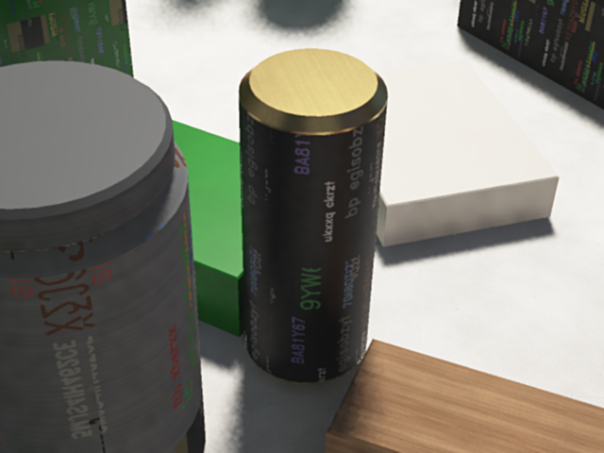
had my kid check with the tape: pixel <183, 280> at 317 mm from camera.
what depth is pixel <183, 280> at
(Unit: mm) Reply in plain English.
The stated value is 317 mm.

